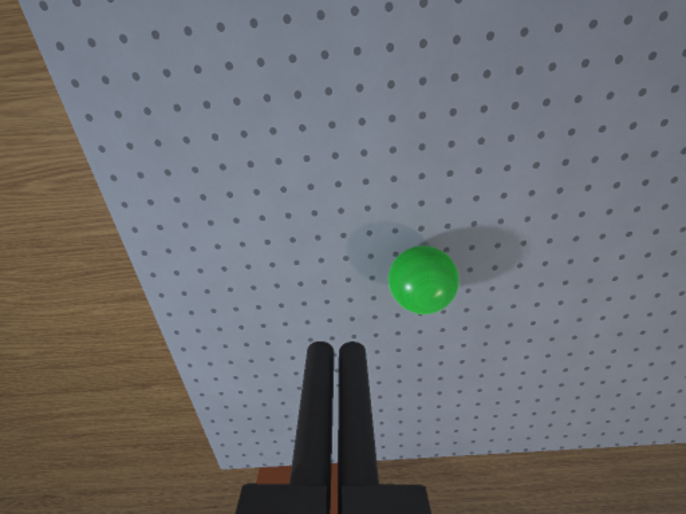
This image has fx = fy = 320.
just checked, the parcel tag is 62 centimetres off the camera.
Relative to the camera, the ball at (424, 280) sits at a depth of 27.9 centimetres.
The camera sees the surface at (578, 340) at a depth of 38.7 centimetres.
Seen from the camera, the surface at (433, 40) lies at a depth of 25.5 centimetres.
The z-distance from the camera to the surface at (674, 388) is 42.1 centimetres.
